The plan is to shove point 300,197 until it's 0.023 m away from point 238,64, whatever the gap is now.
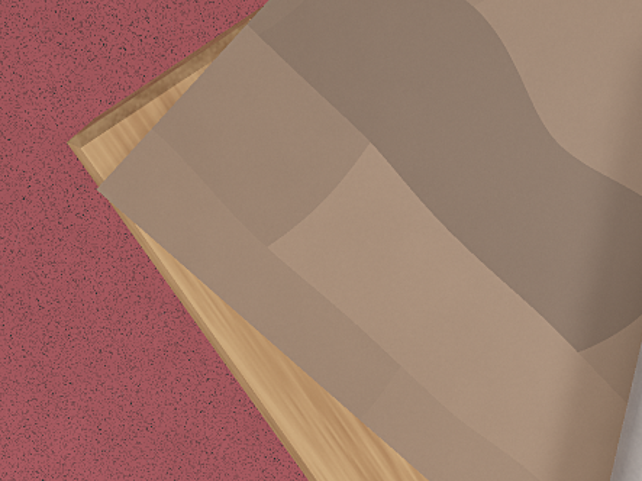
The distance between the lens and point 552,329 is 0.149 m.
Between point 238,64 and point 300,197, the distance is 0.024 m.
